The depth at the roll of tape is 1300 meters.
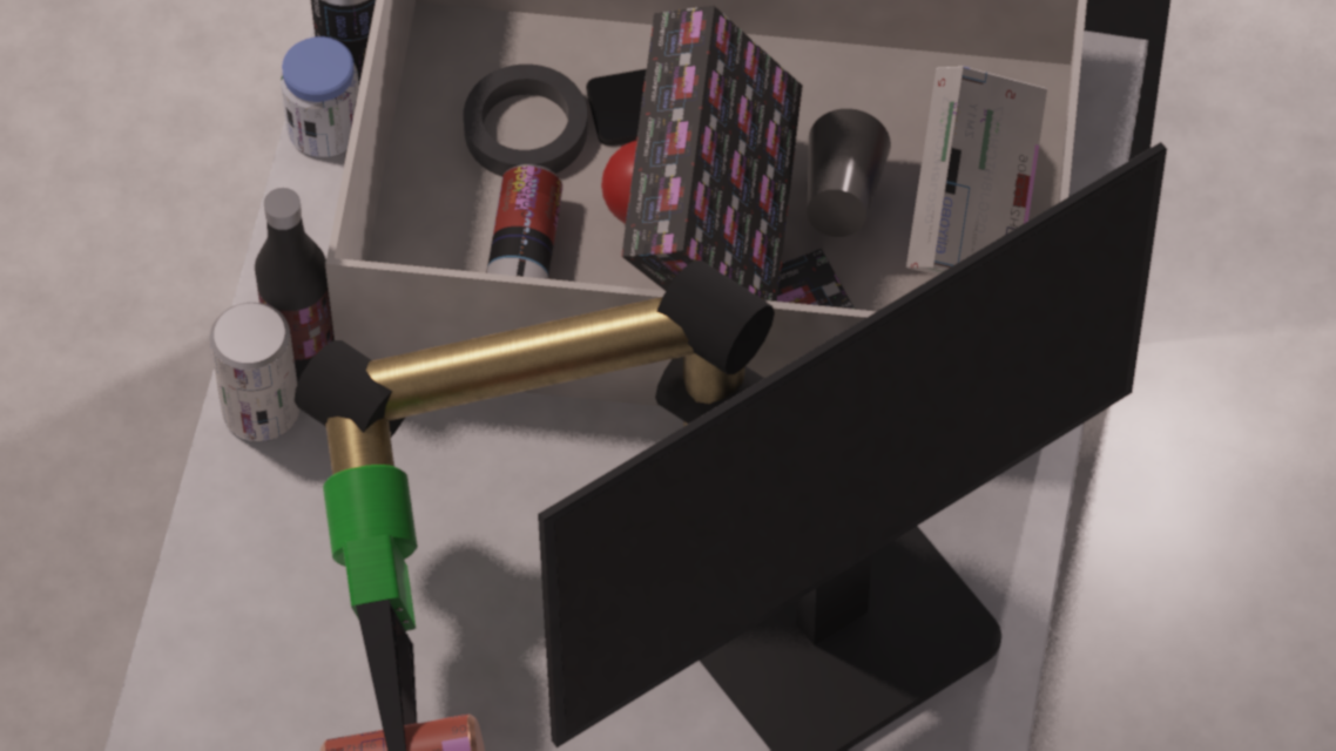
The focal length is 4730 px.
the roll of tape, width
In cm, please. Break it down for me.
1300 meters can't be right, so I'll go by the picture.
Distance ≈ 412.9 cm
Opposite edges: (464, 123), (586, 115)
Size in pixels = sqrt((586 - 464)^2 + (123 - 115)^2) = 122 px
Physical size = distance * size in pixels / focal length = 412.9 * 122 / 4730 = 10.6 cm
